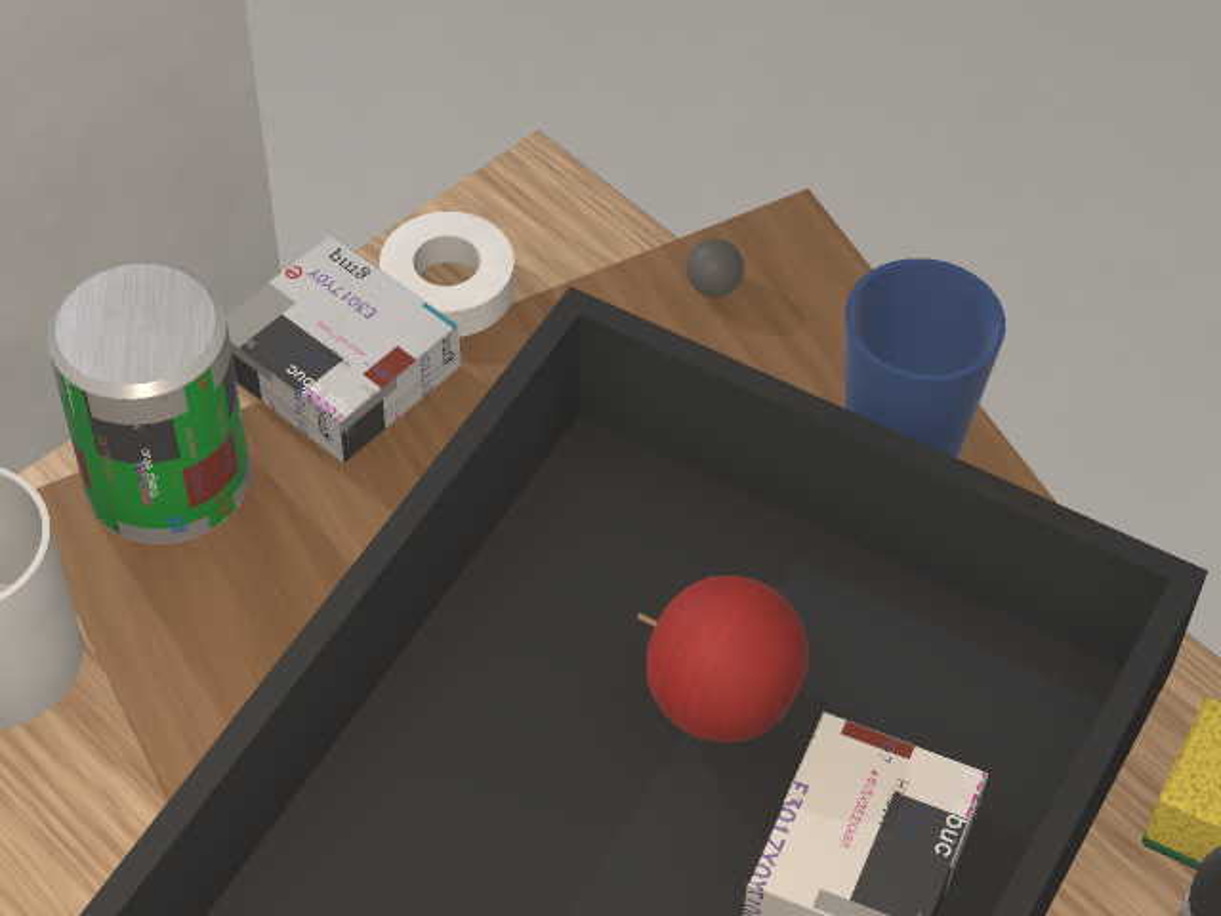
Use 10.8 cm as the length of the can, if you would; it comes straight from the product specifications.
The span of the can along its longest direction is 10.8 cm.
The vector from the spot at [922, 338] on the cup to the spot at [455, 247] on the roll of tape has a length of 20.6 cm.
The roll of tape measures 5.7 cm across.
